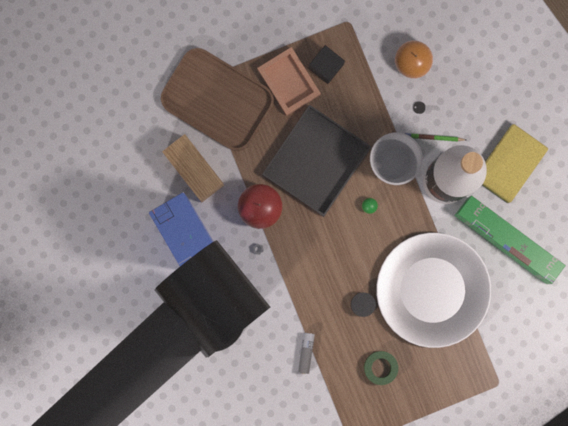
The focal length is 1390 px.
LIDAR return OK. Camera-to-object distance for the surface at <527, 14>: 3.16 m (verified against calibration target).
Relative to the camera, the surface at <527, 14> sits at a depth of 3.16 m.
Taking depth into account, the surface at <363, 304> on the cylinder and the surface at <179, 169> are 0.51 m apart.
